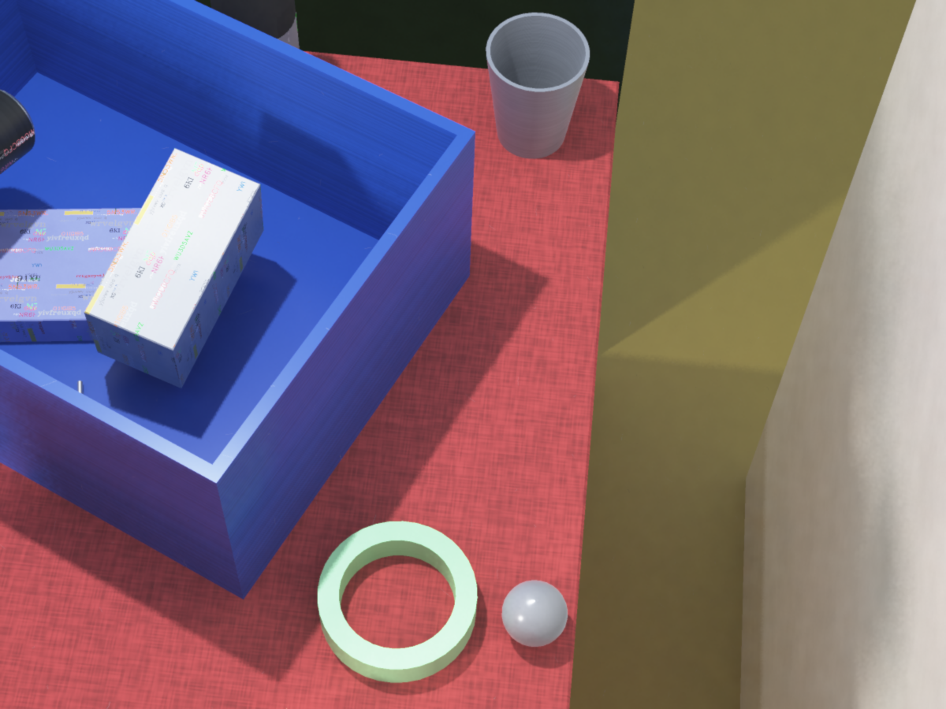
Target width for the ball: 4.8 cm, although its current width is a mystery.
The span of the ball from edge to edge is 4.1 cm.
